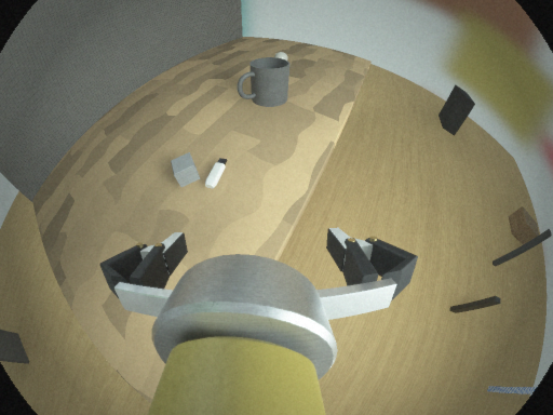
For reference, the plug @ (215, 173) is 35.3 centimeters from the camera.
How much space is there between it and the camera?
35.3 centimeters
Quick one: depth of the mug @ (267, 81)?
42.4 centimeters
